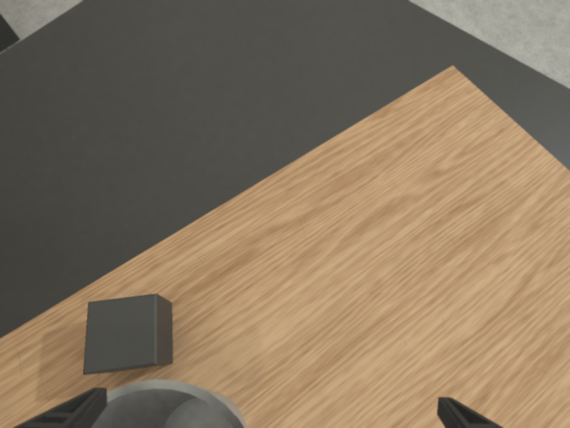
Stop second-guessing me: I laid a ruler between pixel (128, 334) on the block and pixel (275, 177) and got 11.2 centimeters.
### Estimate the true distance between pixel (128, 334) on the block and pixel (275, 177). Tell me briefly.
It comes to 11.2 centimeters.

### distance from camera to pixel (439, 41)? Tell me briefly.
The depth is 26 centimeters.

